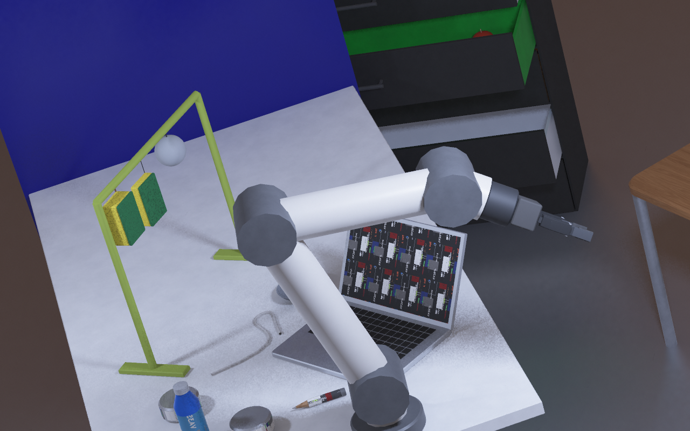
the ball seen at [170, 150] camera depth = 517 centimeters.
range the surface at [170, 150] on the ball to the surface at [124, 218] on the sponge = 25 centimeters.
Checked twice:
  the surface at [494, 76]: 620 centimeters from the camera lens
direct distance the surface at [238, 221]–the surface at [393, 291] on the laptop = 69 centimeters.
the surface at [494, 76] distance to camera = 620 centimeters.
